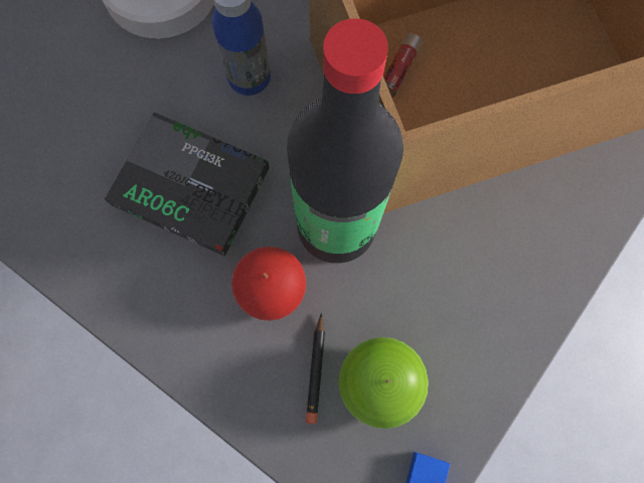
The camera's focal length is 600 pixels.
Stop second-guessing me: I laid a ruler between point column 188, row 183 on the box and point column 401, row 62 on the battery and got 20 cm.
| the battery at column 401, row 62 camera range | 49.2 cm |
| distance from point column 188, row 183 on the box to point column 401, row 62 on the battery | 20 cm |
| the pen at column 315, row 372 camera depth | 44 cm |
